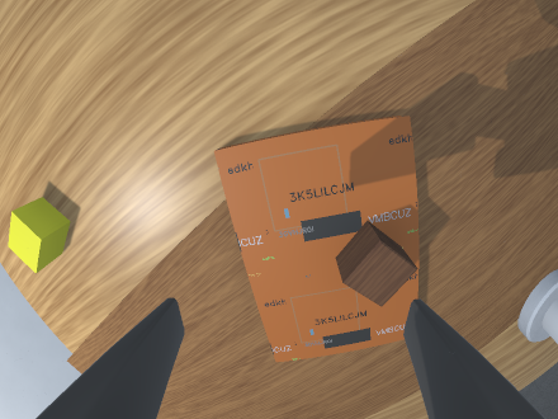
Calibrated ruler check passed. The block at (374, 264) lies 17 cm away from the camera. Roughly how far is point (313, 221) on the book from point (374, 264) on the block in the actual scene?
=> It comes to 5.3 cm.
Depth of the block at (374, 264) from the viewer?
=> Depth: 17 cm.
